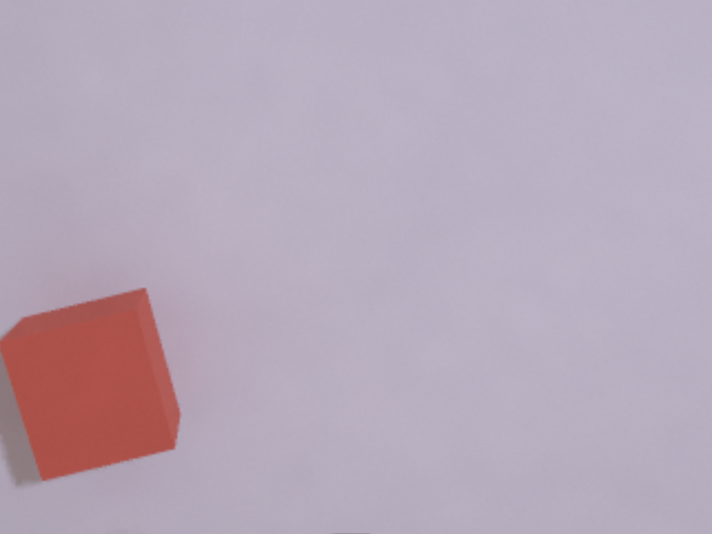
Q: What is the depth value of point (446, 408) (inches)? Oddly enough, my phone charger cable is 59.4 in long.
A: around 10.5 in
